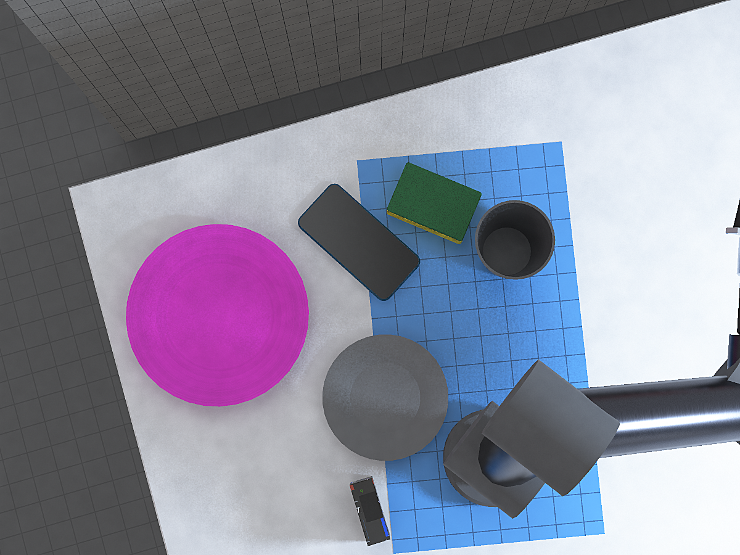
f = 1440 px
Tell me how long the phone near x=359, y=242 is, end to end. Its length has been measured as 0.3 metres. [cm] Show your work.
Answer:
Physical span = 30.0 cm (given)
Answer: 30.0 cm
